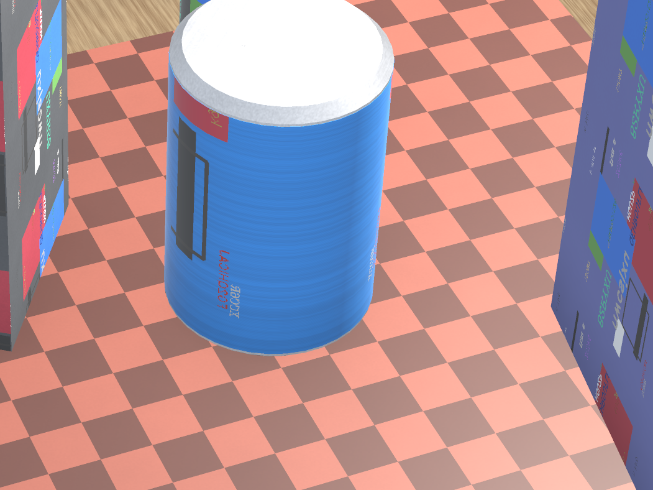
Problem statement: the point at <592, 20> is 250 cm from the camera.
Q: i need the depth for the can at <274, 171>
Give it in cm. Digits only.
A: 84
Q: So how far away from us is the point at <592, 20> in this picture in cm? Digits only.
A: 250
